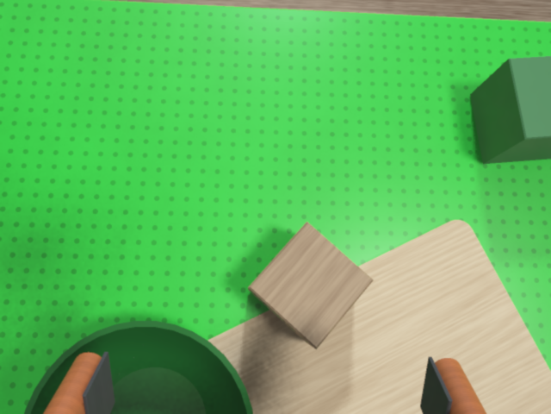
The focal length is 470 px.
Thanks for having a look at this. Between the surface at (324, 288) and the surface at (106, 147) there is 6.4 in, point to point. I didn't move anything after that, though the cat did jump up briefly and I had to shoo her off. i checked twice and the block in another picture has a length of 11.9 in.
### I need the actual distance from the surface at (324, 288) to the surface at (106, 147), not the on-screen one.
6.4 in

